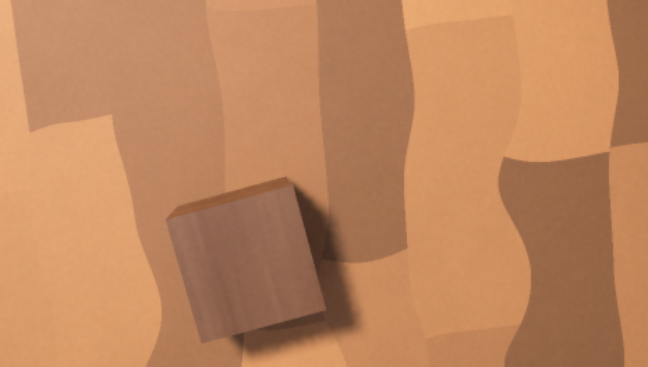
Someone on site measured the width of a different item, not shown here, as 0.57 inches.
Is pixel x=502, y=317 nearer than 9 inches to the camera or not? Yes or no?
no
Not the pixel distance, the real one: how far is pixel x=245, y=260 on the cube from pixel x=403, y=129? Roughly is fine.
3 inches
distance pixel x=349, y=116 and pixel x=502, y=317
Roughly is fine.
4 inches
